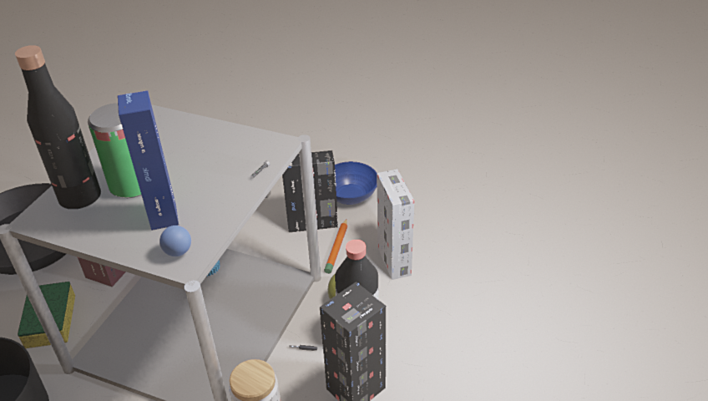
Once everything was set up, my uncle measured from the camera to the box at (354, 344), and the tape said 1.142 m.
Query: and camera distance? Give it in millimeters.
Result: 1142 mm.
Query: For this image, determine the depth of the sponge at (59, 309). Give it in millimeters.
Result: 1403 mm.
